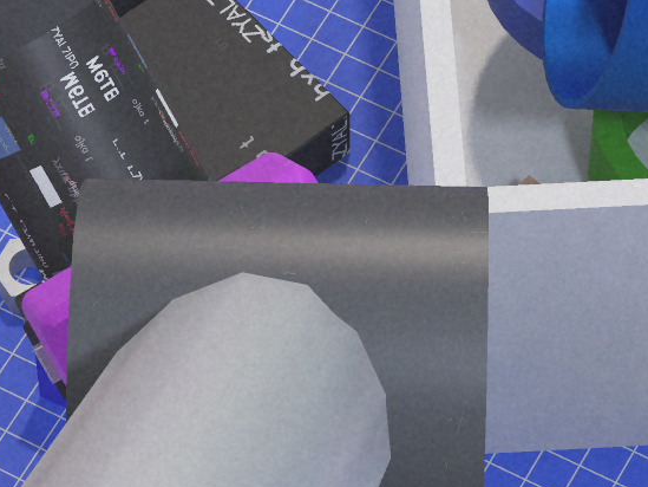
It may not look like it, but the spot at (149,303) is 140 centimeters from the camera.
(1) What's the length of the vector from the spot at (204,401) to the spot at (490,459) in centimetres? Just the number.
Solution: 87.4
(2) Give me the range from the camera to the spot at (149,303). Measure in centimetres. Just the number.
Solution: 140
